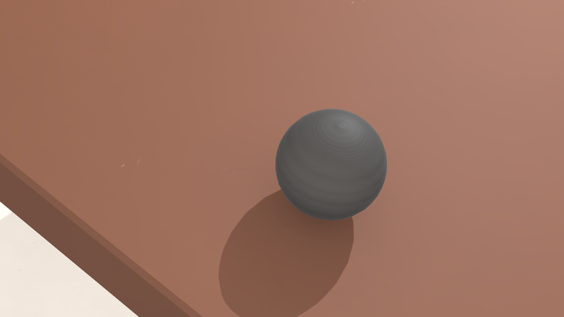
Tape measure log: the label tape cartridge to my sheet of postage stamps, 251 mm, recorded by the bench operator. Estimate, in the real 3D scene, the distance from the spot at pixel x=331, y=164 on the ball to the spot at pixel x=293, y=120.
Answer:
Approximately 69 mm
